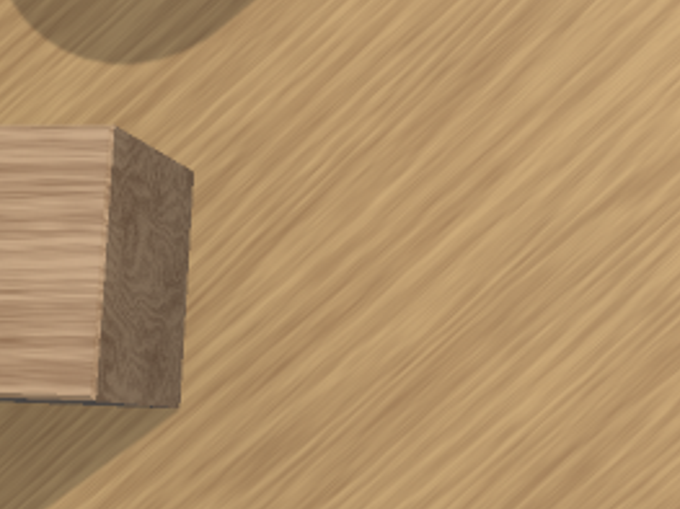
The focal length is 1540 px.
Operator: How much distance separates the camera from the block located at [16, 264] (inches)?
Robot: 12
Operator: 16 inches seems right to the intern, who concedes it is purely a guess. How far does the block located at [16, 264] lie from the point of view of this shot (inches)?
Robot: 12
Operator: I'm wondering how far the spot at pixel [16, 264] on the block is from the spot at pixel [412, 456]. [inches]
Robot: 4
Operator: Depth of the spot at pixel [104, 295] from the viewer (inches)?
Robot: 12
